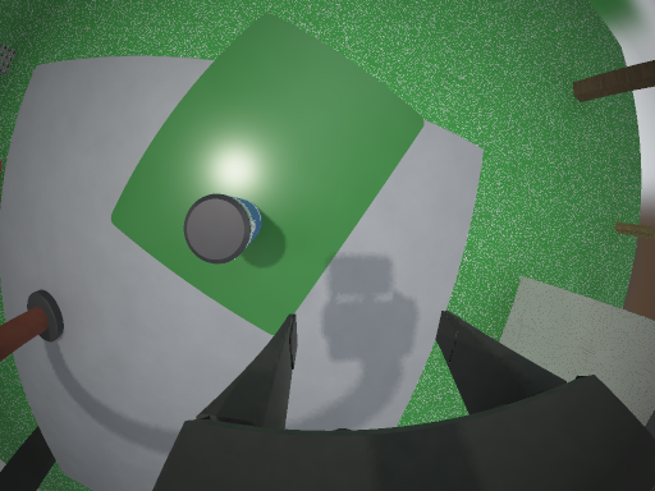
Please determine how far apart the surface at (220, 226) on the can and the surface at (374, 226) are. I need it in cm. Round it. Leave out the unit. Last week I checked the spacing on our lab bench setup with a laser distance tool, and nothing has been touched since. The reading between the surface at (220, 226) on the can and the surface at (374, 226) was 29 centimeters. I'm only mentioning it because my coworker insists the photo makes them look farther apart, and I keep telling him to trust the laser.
29
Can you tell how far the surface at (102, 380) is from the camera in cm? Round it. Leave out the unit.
41
